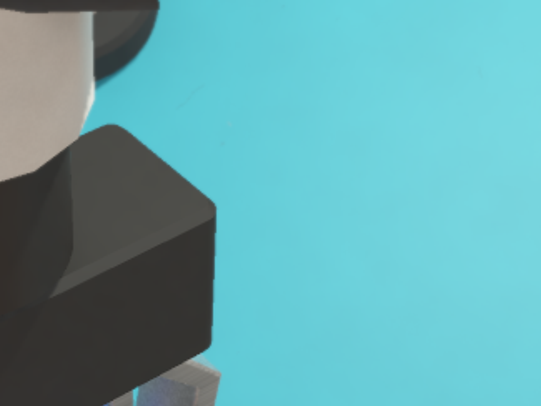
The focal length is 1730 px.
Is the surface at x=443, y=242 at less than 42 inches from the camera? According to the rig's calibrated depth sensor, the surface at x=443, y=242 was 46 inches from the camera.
no
